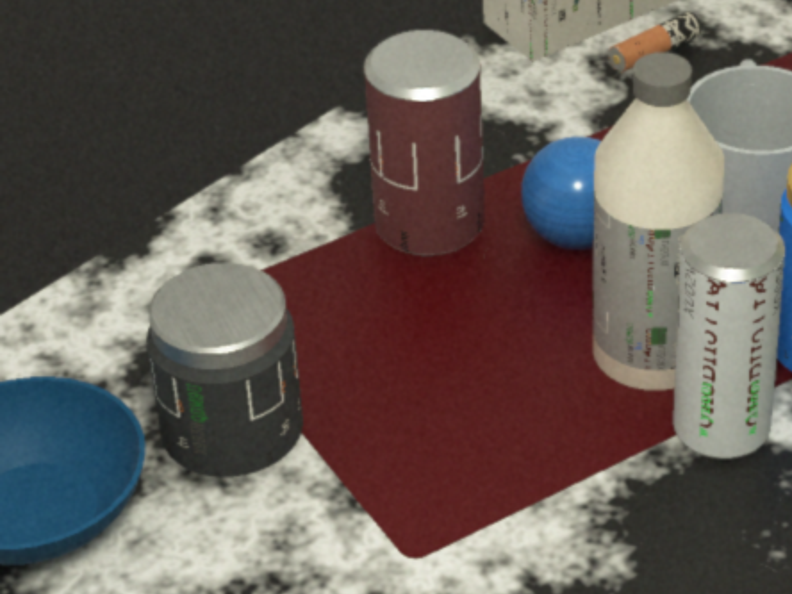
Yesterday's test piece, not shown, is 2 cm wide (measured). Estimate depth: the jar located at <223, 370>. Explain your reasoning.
Actual span ≈ 7.5 cm
Edges: (152, 380), (296, 359)
Apparent span = √((296 - 152)² + (380 - 359)²) = 146 px
Focal length ≈ 2360 px
Distance from the camera = focal length × actual span / apparent span = 2360 × 7.5 / 146 = 121.2 cm
